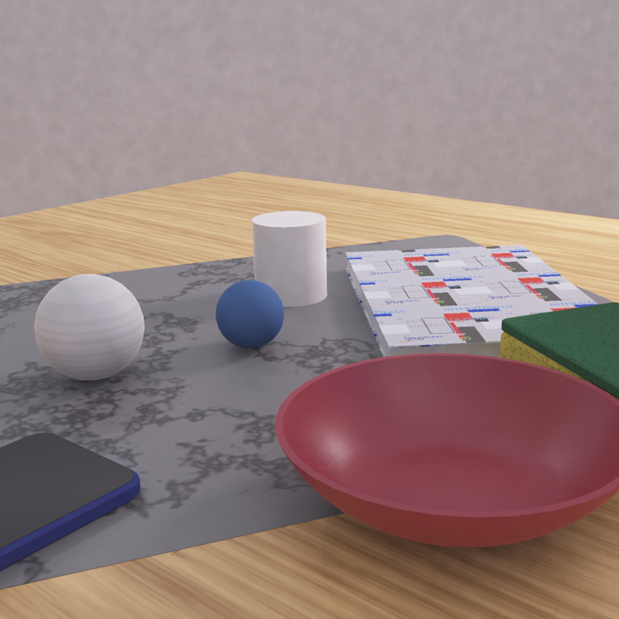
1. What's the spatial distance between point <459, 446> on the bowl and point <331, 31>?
approx. 316.6 centimeters
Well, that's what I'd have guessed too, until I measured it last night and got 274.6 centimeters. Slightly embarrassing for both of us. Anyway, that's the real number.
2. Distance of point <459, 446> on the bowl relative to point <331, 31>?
274.6 centimeters
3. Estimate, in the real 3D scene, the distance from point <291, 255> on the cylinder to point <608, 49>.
approx. 296.9 centimeters
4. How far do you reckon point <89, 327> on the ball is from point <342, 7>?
approx. 270.2 centimeters
